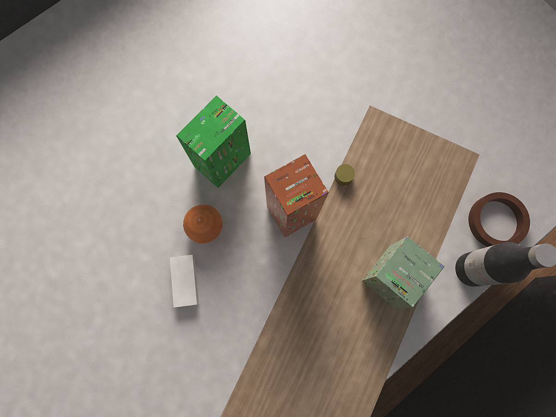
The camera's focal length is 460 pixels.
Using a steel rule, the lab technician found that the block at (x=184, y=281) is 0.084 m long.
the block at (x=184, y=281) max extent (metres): 0.084
